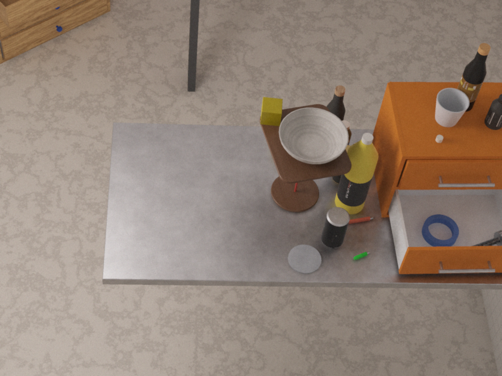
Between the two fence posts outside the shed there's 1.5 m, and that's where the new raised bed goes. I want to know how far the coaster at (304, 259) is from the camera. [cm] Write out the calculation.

Physical size ≈ 9.4 cm
Opposite edges: (288, 259), (321, 259)
Size in pixels = 321 - 288 = 33 px
Focal length ≈ 960 px
Depth = focal length × physical size / size in pixels = 960 × 9.4 / 33 = 273.5 cm
